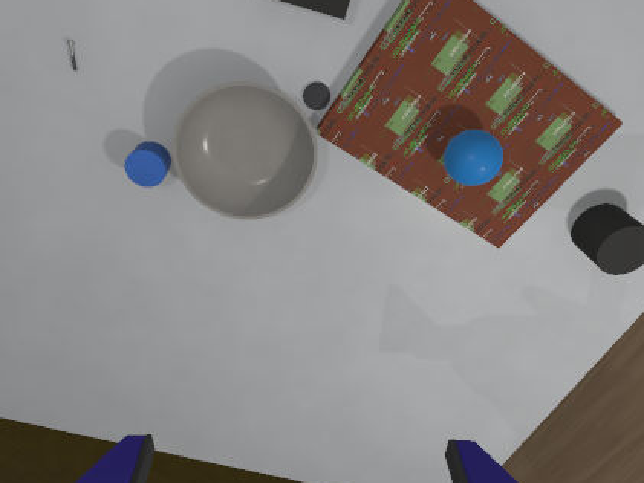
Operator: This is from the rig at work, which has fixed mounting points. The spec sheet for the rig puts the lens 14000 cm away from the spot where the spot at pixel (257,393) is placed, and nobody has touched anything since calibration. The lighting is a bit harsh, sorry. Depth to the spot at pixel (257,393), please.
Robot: It looks closer to 53.1 cm, so I'd double-check that 14000 cm.
